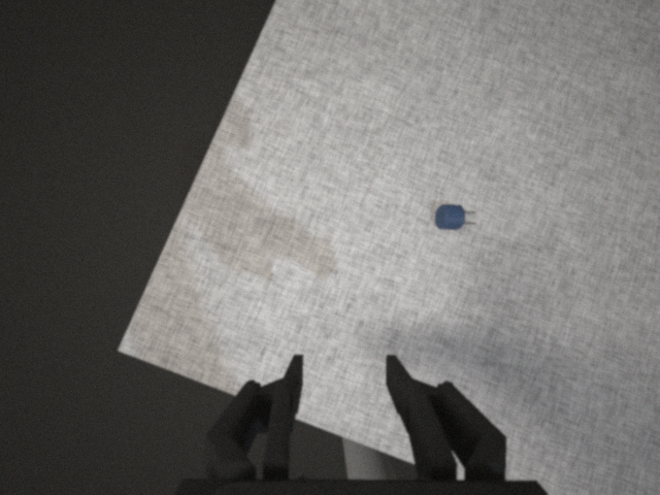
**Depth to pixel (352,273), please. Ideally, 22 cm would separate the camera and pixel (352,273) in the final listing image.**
29 cm

